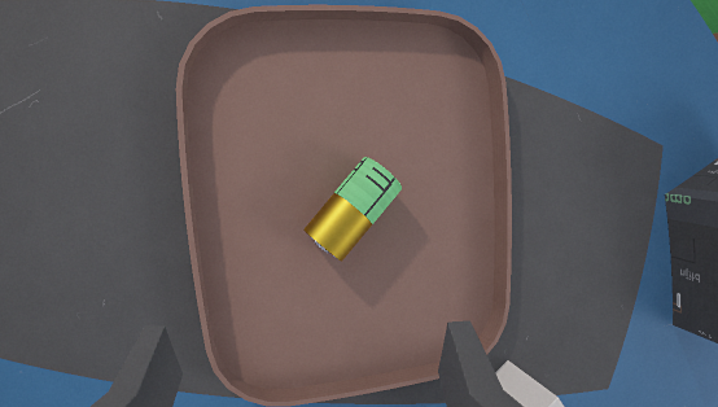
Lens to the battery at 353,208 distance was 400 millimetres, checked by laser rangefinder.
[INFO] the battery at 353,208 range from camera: 400 millimetres
